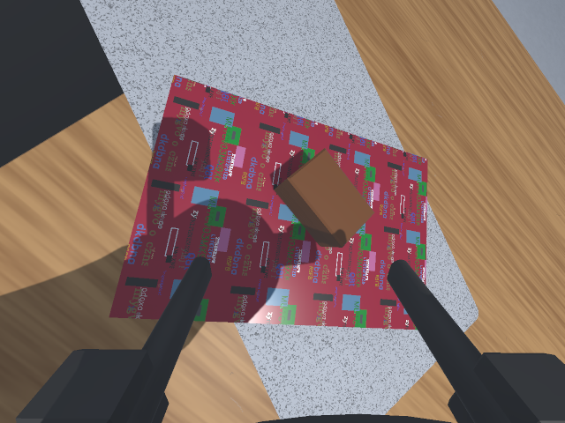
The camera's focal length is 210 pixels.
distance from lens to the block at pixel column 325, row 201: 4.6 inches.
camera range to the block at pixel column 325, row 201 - 4.6 inches.
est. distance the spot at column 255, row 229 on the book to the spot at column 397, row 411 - 7.6 inches.
